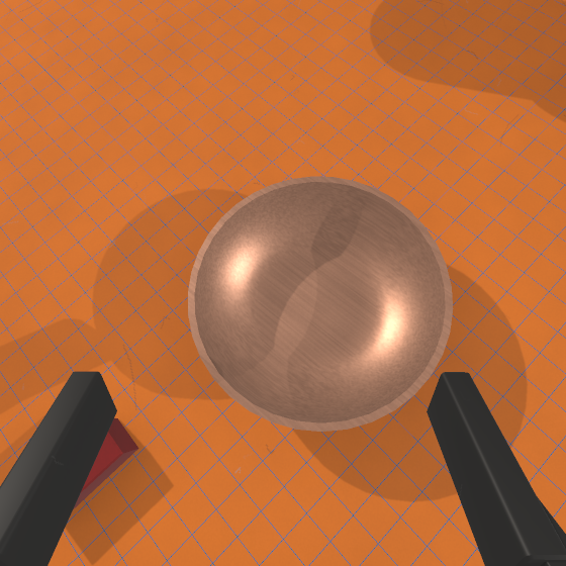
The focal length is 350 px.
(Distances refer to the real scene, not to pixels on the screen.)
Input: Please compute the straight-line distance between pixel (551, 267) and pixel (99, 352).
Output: about 0.231 m
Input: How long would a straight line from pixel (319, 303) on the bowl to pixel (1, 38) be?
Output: about 0.298 m
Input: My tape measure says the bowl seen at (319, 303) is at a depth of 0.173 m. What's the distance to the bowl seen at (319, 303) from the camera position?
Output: 0.173 m
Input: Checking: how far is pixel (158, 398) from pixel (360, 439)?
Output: about 0.097 m
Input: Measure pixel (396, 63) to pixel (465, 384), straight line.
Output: about 0.212 m
